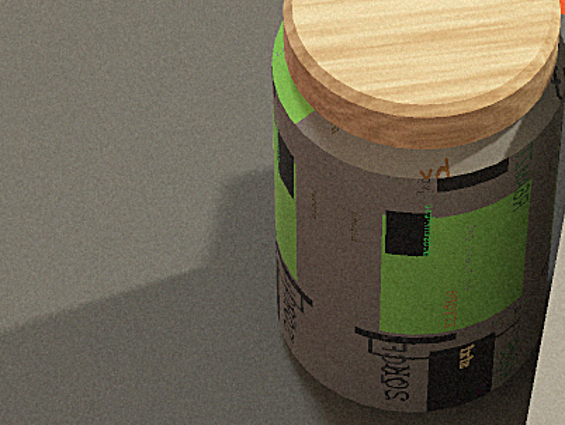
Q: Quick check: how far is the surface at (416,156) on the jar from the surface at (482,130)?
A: 1.6 cm
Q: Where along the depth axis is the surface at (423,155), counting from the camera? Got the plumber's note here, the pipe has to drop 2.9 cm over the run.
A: Somewhere near 67.8 cm.
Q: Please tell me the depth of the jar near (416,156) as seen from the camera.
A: Somewhere near 67.8 cm.
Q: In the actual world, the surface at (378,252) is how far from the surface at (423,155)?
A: 3.4 cm
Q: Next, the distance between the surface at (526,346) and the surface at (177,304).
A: My estimate is 9 cm.
